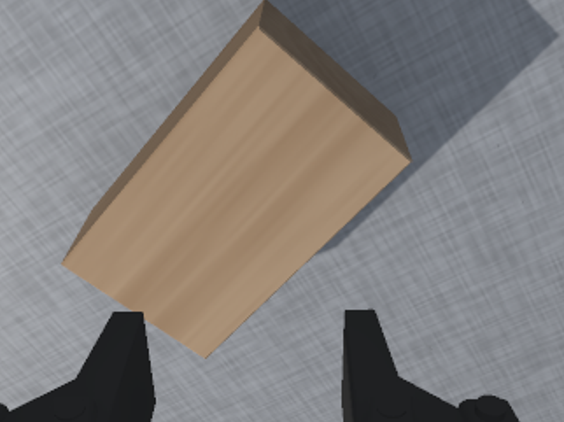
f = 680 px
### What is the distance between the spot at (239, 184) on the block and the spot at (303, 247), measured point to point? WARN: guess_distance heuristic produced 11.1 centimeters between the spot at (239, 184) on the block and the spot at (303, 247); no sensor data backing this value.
2.7 centimeters

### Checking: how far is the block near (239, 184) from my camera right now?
19 centimeters

